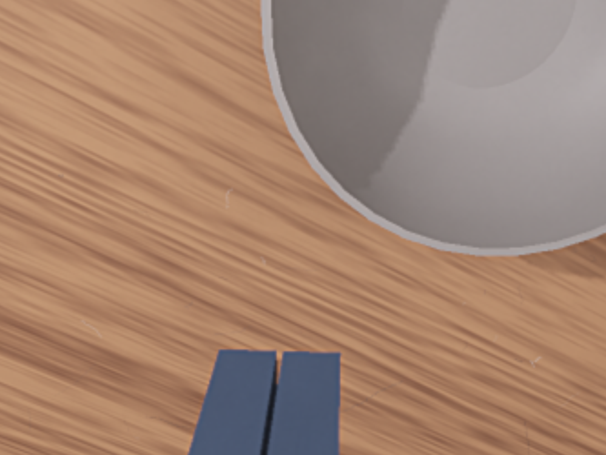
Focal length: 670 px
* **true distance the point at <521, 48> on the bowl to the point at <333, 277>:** 124 millimetres
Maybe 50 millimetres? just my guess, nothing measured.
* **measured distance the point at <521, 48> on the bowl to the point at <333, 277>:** 124 millimetres
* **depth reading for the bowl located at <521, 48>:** 250 millimetres
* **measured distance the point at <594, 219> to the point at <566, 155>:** 31 millimetres
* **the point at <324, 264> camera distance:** 298 millimetres
